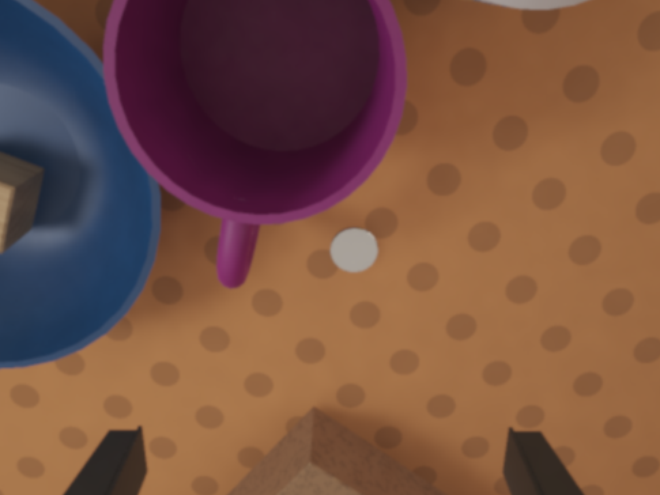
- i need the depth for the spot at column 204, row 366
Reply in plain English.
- The spot at column 204, row 366 is at a depth of 306 millimeters.
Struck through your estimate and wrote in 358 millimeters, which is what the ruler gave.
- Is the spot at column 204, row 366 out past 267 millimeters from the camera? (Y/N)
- Y
